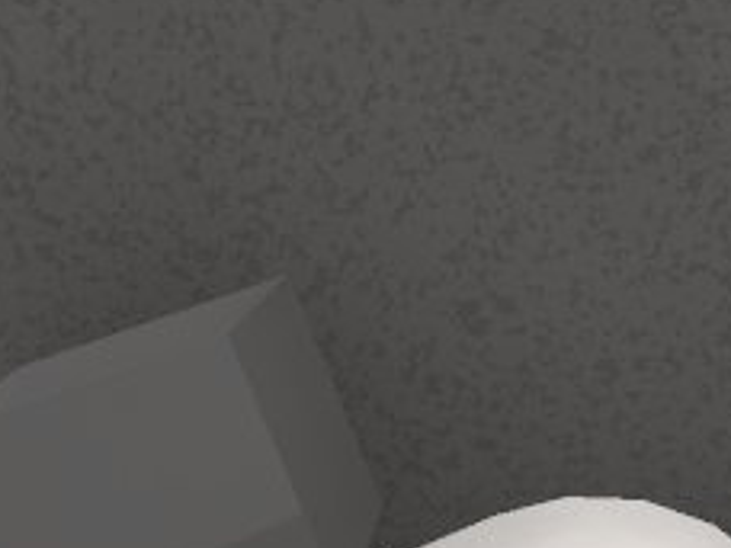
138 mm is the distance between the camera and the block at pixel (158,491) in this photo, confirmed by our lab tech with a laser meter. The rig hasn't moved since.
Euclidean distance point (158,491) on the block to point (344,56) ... 53 mm.
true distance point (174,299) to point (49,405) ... 29 mm.
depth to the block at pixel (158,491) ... 138 mm.
